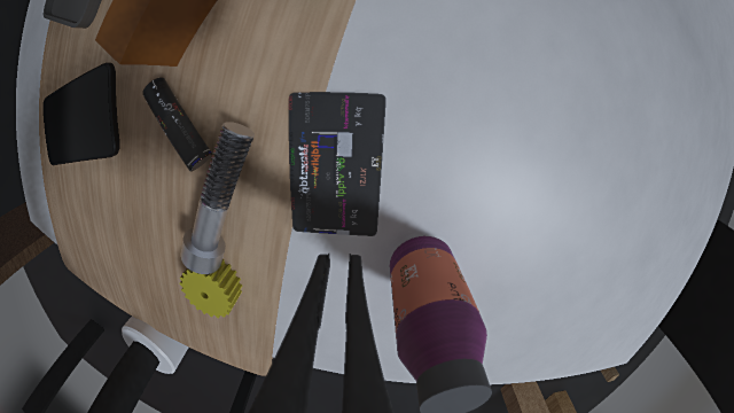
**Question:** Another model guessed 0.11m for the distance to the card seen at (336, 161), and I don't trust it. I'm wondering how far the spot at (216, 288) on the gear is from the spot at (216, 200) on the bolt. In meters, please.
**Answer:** 0.071 m

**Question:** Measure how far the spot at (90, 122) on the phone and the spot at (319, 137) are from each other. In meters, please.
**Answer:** 0.207 m

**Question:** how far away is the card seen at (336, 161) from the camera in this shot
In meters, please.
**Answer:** 0.15 m

